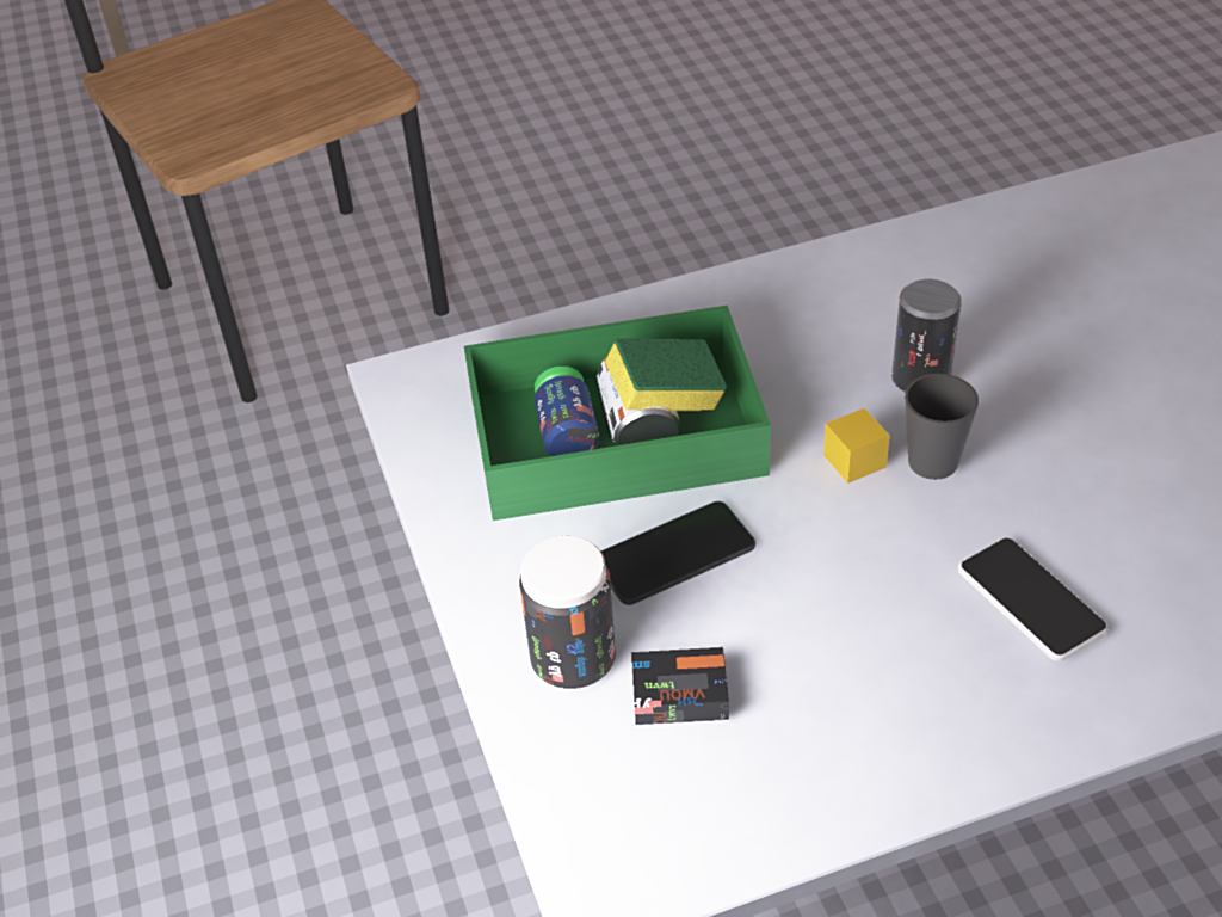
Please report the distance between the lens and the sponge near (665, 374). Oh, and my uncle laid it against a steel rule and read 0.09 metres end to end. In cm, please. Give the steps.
Actual span ≈ 9.0 cm (your figure)
Endpoints: (610, 374), (720, 374)
Apparent span = 720 - 610 = 110 px
Focal length ≈ 1590 px
Distance = focal length · actual span / apparent span = 1590 · 9.0 / 110 = 130.1 cm
